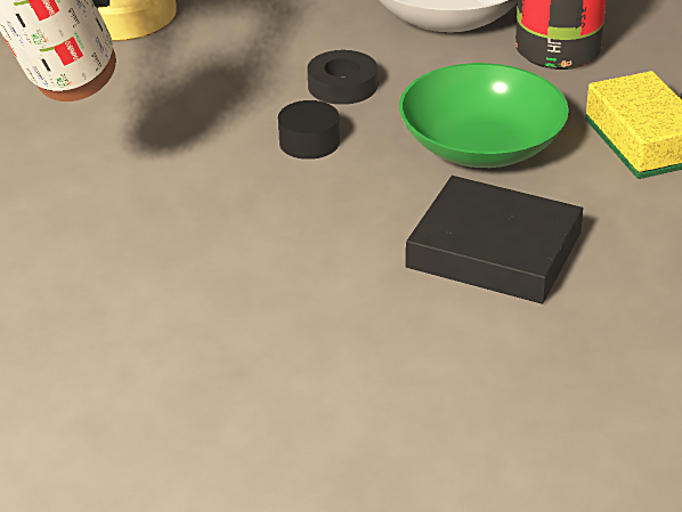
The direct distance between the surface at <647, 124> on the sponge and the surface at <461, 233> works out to 0.2 m.
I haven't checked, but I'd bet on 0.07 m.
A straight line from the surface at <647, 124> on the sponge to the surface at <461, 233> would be 0.2 m long.
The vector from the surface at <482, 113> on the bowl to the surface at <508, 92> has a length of 0.03 m.
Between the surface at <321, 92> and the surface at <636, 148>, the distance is 0.28 m.
